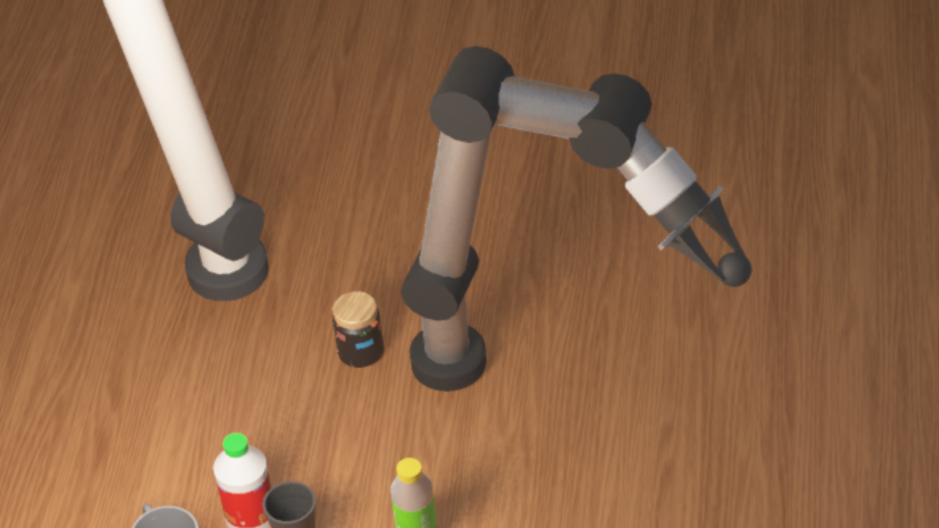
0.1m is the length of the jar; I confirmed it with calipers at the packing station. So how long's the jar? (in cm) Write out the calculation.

Actual size = 10.0 cm (your figure)
There's nothing to calculate: the length is 10.0 cm.
